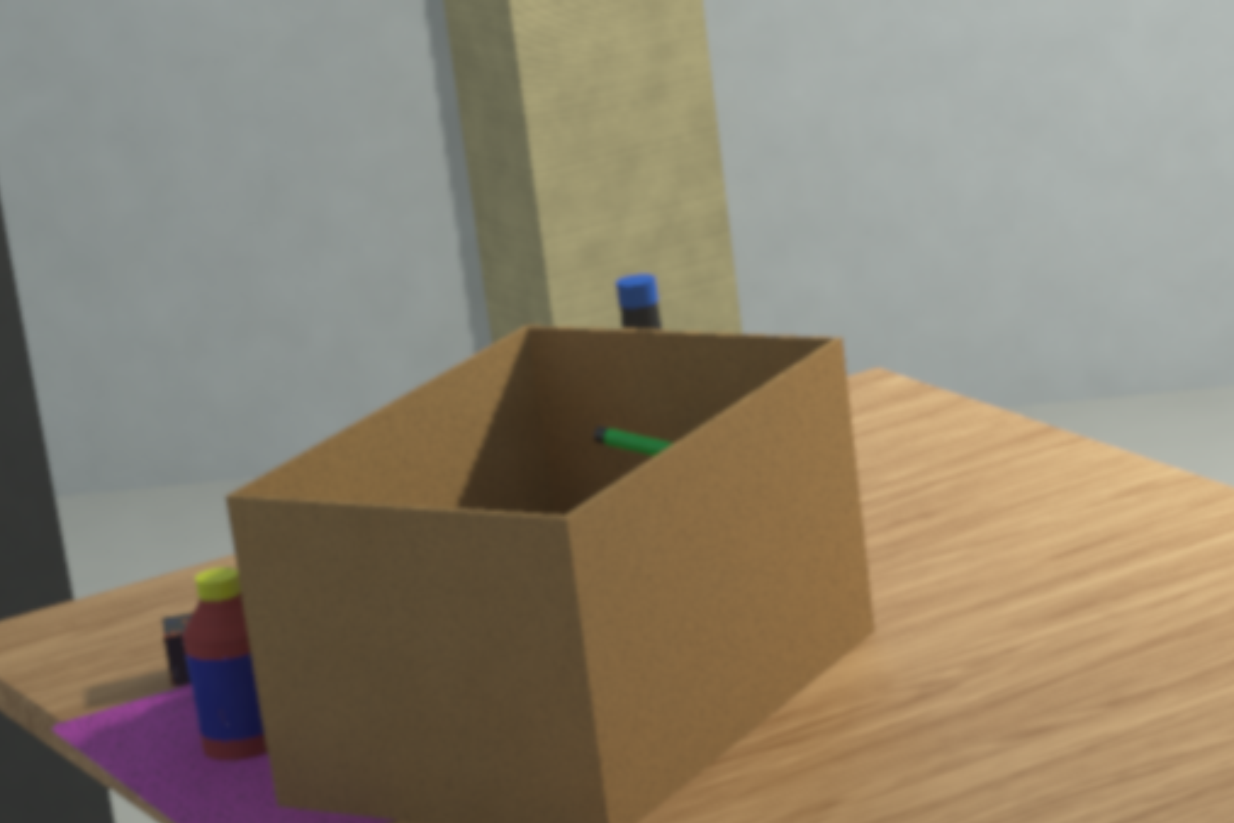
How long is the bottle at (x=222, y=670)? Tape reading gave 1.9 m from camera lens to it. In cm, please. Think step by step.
Depth = 190.0 cm (from the question)
Endpoints: (204, 570), (236, 757)
Size in pixels = sqrt((236 - 204)^2 + (757 - 570)^2) = 190 px
Focal length: about 3860 px
Physical size = depth * size in pixels / focal length = 190.0 * 190 / 3860 = 9.4 cm
